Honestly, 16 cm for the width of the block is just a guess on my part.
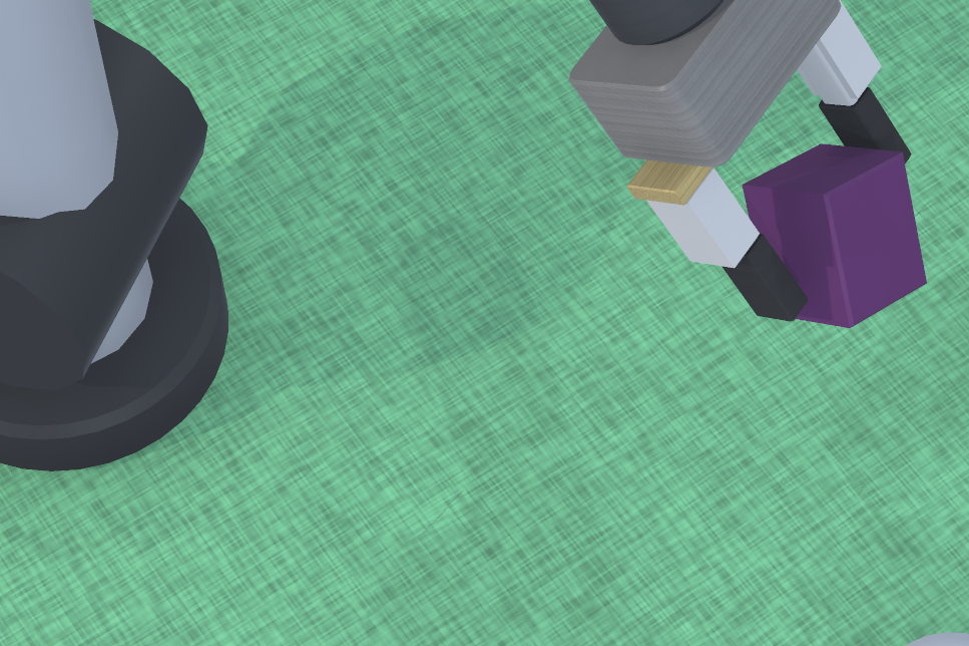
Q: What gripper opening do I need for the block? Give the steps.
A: Distance from the camera ≈ 81.5 cm
Edges: (781, 261), (911, 200)
Apparent size = √((911 − 781)² + (261 − 200)²) = 144 px
Focal length ≈ 2610 px
True size = distance from the camera × apparent size ÷ focal length = 81.5 × 144 ÷ 2610 = 4.5 cm
